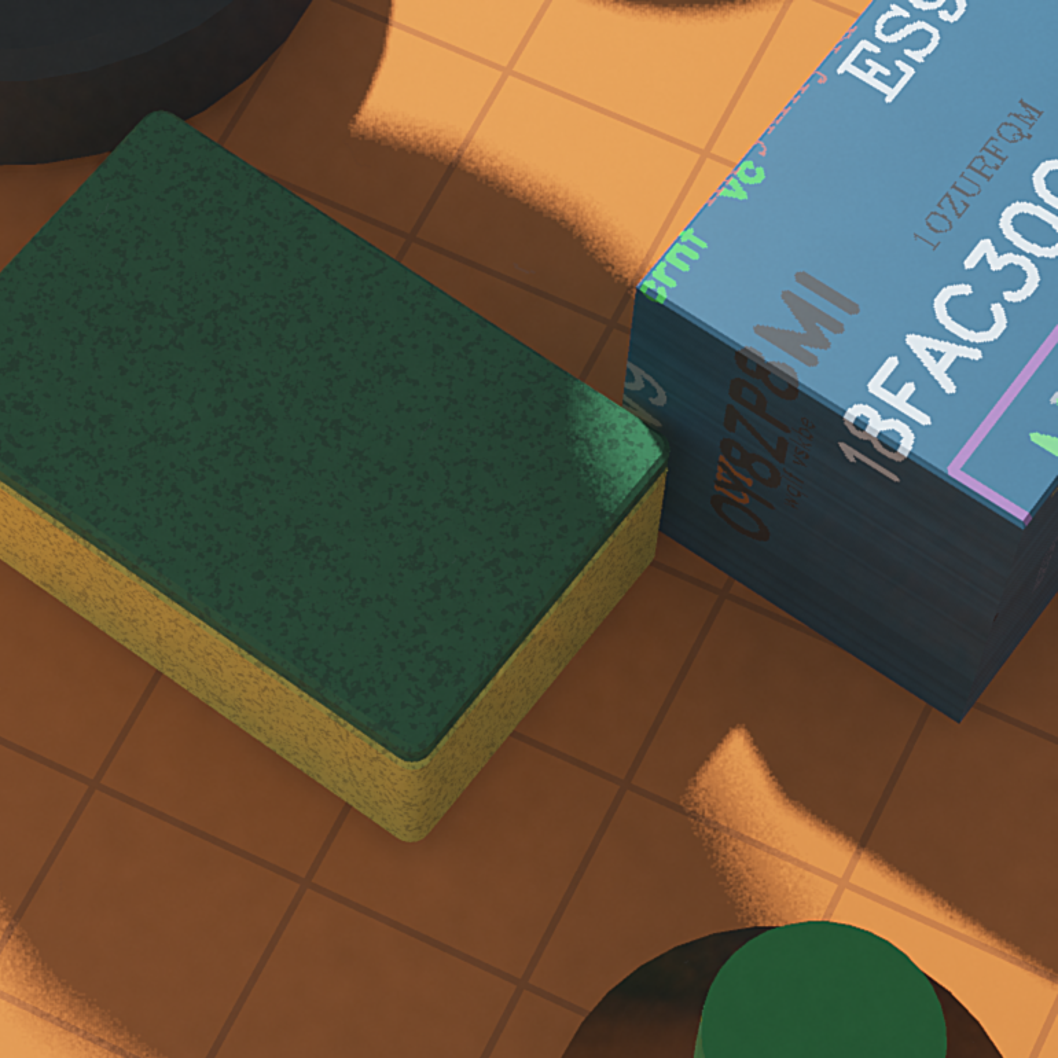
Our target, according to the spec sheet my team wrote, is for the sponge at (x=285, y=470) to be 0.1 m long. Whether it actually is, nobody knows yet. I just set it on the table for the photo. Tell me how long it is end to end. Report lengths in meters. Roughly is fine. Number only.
0.12
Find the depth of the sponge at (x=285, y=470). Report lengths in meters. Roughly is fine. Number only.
0.63
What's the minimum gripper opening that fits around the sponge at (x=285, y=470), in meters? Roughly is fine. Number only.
0.08
